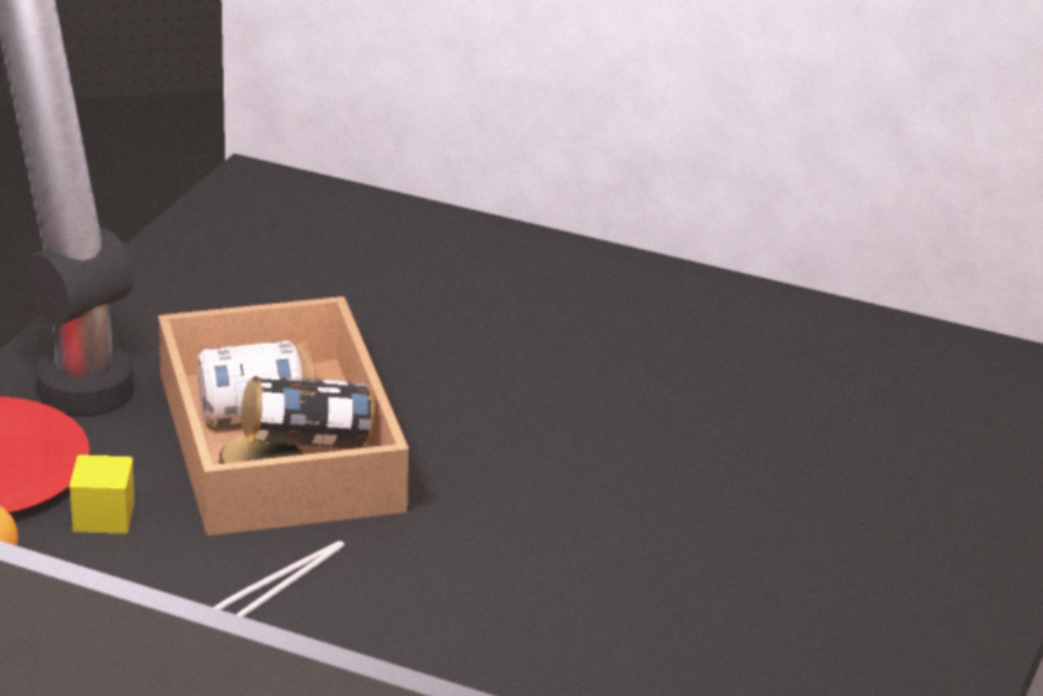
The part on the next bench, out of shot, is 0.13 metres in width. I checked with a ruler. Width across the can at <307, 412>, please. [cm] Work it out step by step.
Depth ~ 246.6 cm
Endpoints: (305, 444), (310, 379)
Size in pixels = sqrt((310 - 305)**2 + (444 - 379)**2) = 65 px
Focal length ~ 2500 px
Real size = depth * size in pixels / focal length = 246.6 * 65 / 2500 = 6.4 cm
